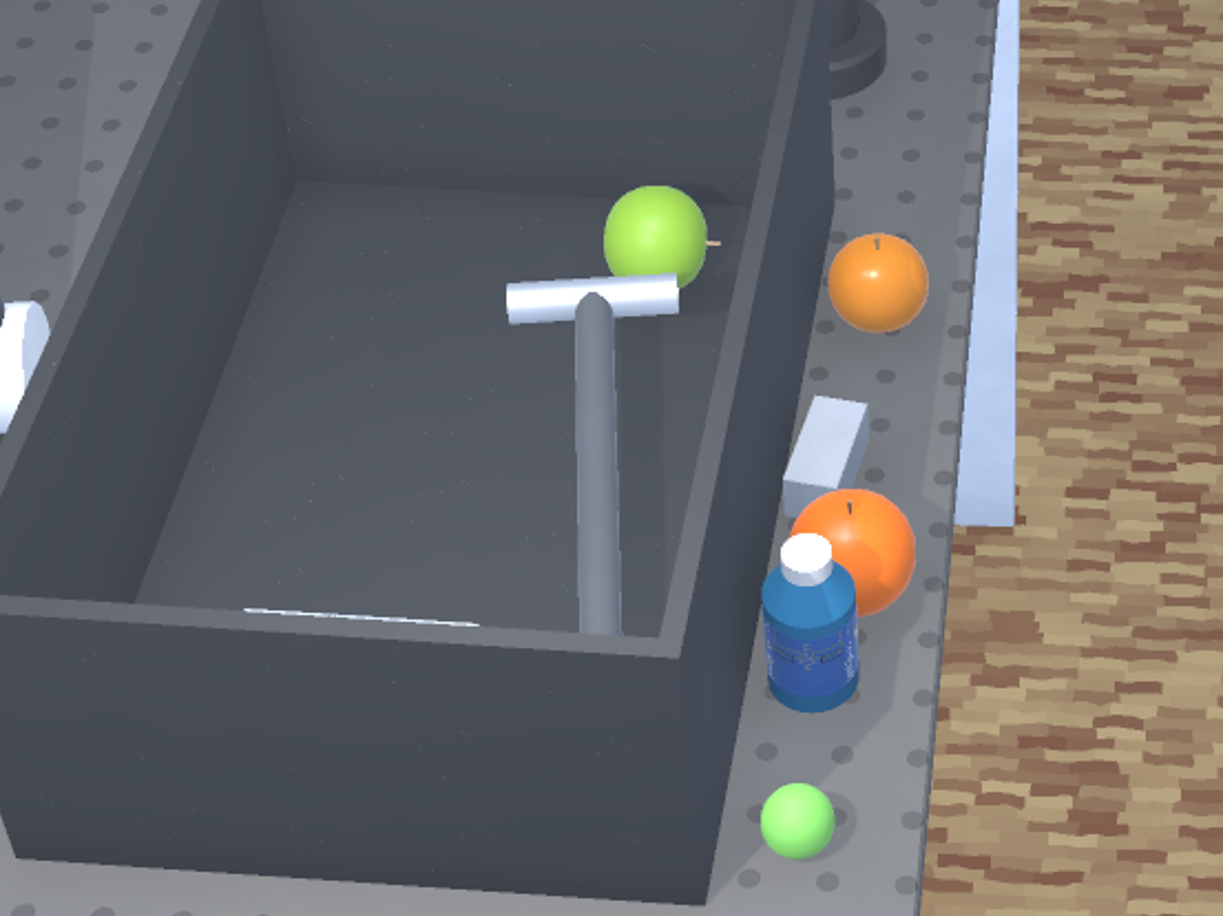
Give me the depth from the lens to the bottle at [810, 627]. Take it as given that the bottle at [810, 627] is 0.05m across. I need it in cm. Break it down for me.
Physical span ≈ 5.0 cm, as given
Edges: (763, 626), (856, 619)
Apparent span = √((856 − 763)² + (626 − 619)²) = 93 px
Focal length ≈ 3030 px
Depth = focal length × physical span ÷ apparent span = 3030 × 5.0 ÷ 93 = 162.9 cm
